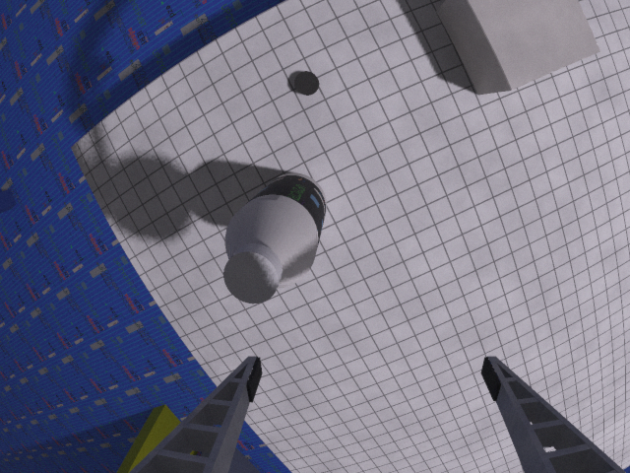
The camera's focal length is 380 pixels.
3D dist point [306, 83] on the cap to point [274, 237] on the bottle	6 inches.
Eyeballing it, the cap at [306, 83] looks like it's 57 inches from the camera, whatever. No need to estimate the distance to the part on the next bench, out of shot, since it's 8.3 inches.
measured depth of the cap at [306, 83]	12 inches.
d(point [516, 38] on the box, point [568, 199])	8 inches.
